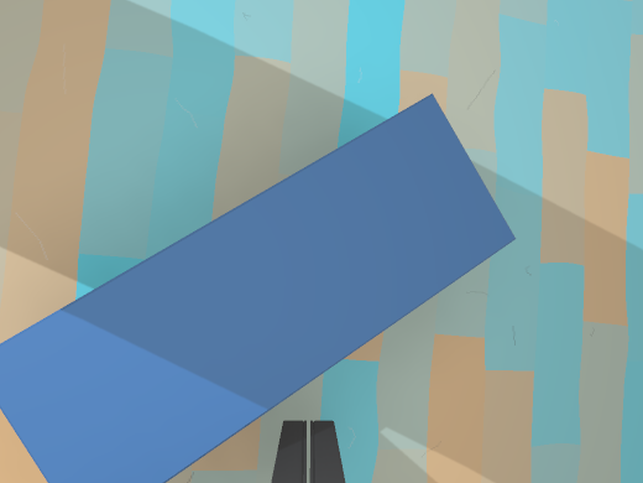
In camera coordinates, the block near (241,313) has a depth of 0.119 m.
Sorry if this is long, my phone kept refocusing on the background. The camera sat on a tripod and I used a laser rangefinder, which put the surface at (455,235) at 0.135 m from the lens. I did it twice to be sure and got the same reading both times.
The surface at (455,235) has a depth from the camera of 0.135 m.
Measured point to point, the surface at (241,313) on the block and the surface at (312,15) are 0.105 m apart.
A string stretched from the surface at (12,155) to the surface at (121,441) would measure 0.087 m.
